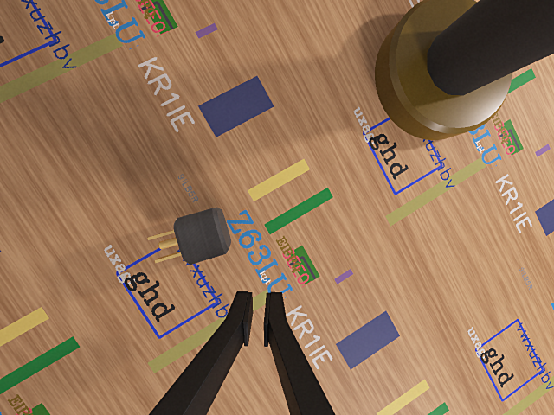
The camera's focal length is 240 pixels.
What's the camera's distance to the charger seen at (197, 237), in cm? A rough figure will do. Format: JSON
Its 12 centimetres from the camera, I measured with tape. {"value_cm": 12}
